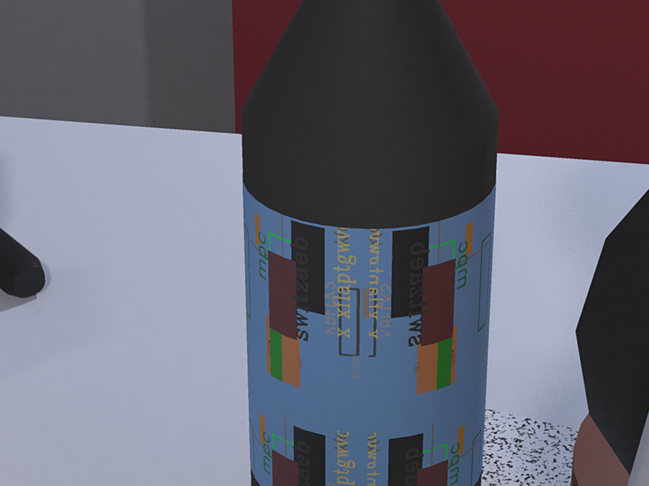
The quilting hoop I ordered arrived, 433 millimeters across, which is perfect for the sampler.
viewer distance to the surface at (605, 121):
2054 millimeters
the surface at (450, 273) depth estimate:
376 millimeters
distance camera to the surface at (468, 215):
373 millimeters
